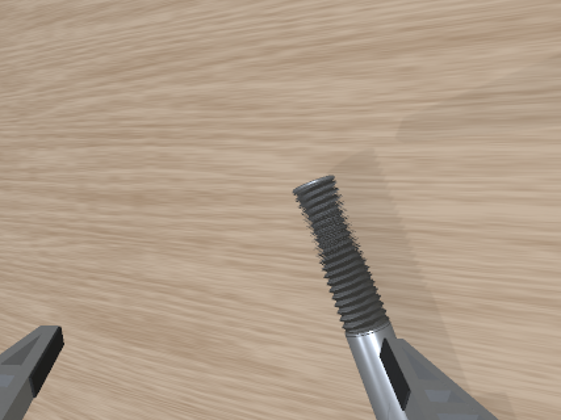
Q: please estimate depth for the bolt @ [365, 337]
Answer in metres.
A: 0.169
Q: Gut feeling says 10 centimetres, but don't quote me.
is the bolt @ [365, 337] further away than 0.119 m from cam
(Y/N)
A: Y
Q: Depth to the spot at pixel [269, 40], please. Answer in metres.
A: 0.208
